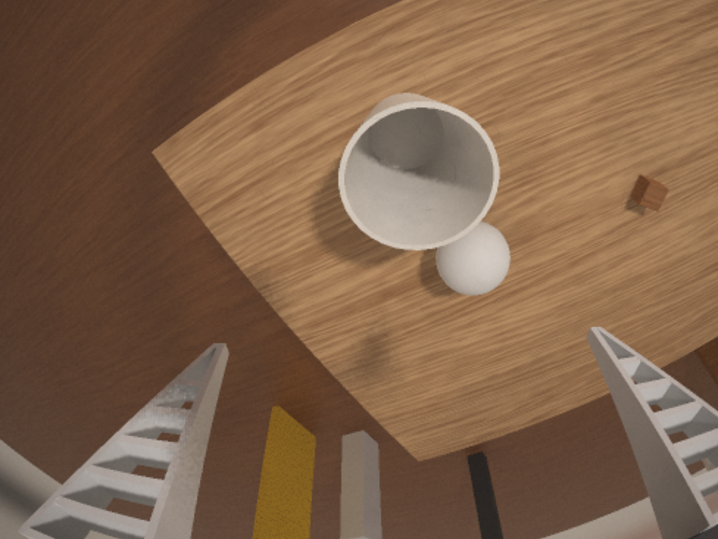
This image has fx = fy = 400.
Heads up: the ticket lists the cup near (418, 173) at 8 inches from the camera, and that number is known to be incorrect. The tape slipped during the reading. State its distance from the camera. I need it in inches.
The z-distance from the camera to the cup near (418, 173) is 11 inches.

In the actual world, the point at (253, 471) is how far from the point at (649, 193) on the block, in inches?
As the crow flies, the point at (649, 193) on the block to the point at (253, 471) is 97 inches.

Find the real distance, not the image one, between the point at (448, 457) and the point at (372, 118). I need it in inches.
As the crow flies, the point at (448, 457) to the point at (372, 118) is 87 inches.

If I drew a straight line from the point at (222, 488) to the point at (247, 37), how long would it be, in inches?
Measured in 3D, the distance from the point at (222, 488) to the point at (247, 37) is 104 inches.

